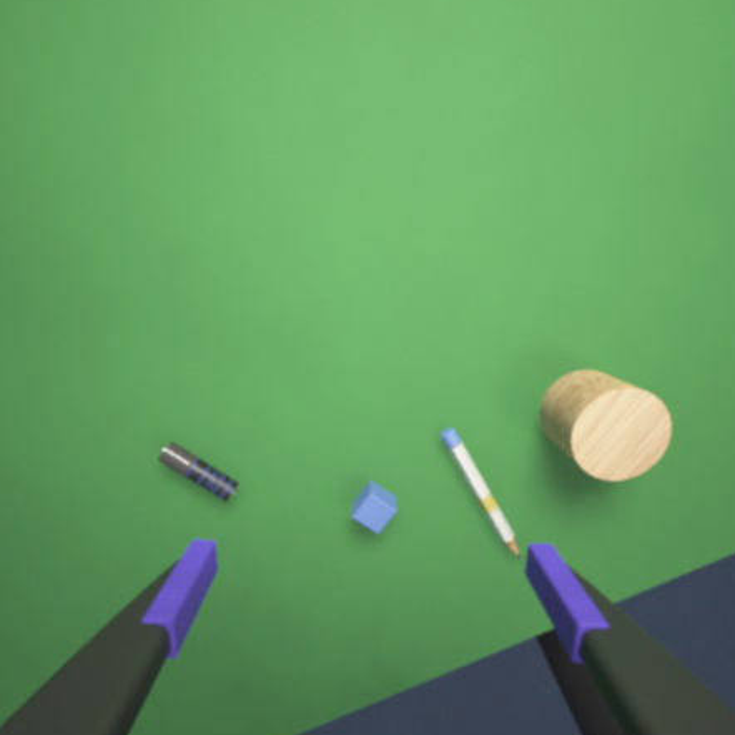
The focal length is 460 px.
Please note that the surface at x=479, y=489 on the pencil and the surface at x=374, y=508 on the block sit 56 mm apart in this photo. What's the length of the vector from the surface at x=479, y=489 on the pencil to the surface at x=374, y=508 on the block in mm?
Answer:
It comes to 56 mm.
